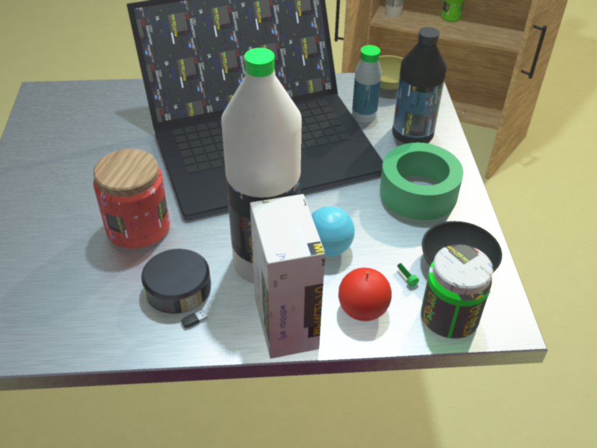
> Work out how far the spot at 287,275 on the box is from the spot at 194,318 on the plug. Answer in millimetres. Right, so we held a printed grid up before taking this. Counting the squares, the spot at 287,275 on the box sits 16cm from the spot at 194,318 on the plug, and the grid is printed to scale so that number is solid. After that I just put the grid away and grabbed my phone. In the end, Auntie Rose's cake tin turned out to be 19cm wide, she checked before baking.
160
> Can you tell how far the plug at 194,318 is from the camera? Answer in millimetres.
726
